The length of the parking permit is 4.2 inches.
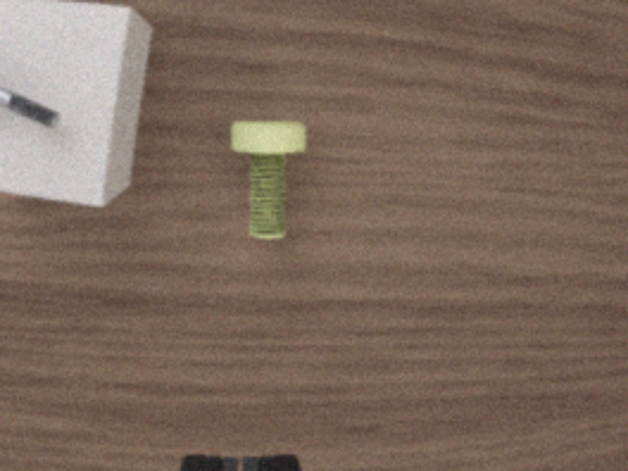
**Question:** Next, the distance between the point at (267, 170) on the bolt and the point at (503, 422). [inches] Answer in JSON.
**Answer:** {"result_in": 9.9}

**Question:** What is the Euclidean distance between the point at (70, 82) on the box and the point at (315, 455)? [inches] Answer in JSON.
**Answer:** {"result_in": 10.9}

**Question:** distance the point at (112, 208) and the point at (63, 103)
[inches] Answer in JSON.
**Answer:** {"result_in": 3.5}

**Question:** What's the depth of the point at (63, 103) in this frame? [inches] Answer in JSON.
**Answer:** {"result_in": 8.5}

